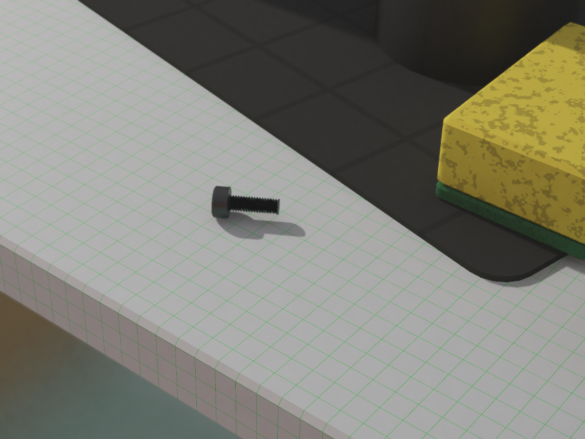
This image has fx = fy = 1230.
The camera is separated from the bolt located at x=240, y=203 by 17.1in.
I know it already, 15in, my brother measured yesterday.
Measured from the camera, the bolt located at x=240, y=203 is 15in away.
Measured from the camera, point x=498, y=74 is 17.6in away.
